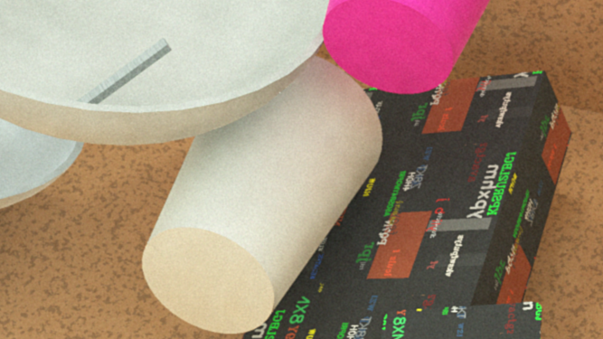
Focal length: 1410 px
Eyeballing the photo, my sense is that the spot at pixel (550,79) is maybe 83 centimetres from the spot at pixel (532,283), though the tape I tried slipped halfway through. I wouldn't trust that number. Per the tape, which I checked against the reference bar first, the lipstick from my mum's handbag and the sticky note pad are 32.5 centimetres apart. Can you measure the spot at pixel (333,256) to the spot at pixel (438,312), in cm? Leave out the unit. 7.7
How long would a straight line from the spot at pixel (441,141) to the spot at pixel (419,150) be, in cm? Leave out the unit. 1
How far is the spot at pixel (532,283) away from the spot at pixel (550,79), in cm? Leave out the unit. 10.3
